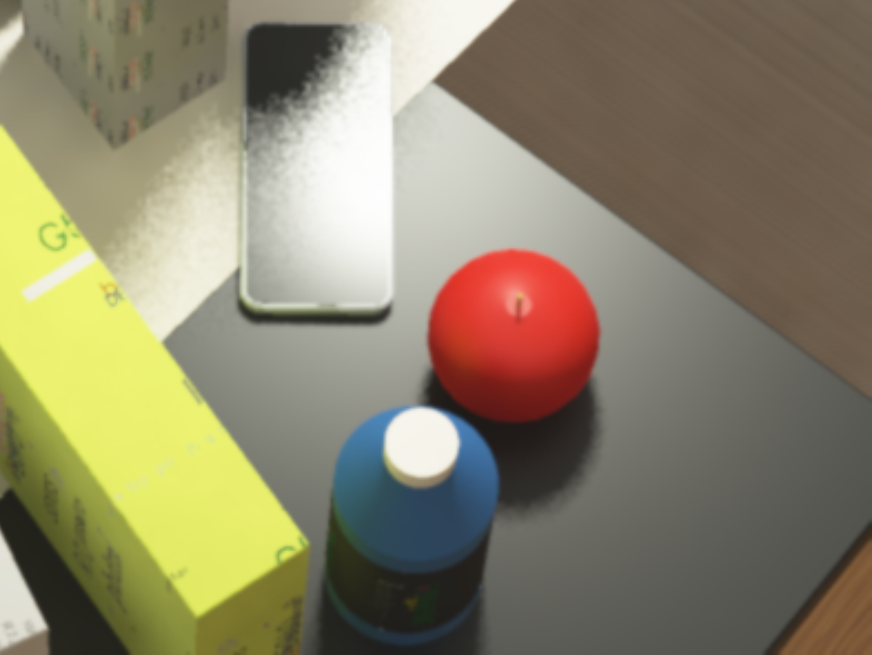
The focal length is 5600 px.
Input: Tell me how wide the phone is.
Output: Approximately 7 cm
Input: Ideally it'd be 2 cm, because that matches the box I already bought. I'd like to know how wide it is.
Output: Approximately 7 cm
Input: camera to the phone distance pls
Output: Approximately 253 cm
